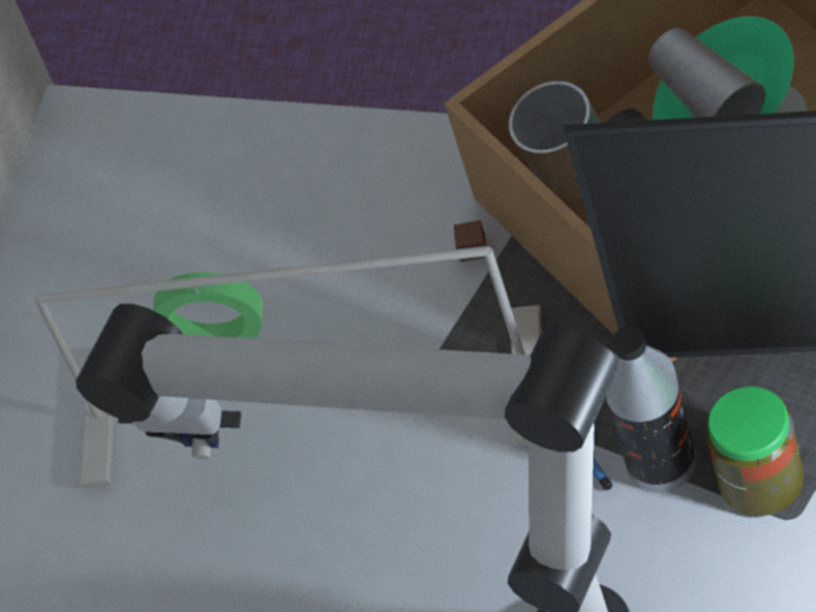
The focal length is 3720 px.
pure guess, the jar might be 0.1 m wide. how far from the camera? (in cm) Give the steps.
Physical size ≈ 8.1 cm
Opposite edges: (712, 461), (795, 441)
Size in the image = √((795 - 712)² + (461 - 441)²) = 85 px
Depth = focal length × physical size / size in the image = 3720 × 8.1 / 85 = 354.5 cm
